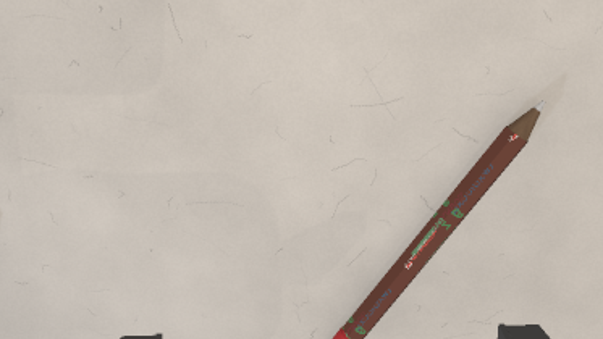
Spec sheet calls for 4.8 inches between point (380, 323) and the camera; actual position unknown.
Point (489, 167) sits 7.4 inches from the camera.
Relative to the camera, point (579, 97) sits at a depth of 7.3 inches.
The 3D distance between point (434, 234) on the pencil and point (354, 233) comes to 1 inch.
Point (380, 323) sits 8.6 inches from the camera.
